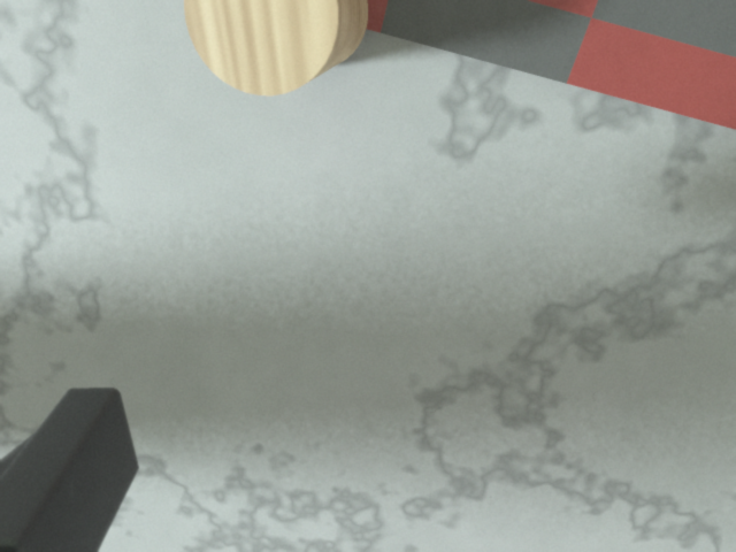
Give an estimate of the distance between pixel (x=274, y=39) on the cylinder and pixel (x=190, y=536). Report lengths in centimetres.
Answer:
23.8 cm.
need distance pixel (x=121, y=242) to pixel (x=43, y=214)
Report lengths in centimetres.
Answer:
2.9 cm.
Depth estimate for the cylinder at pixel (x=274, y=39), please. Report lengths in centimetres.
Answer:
11.9 cm.
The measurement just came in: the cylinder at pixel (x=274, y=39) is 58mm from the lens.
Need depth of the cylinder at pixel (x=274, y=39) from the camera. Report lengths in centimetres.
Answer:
5.8 cm.
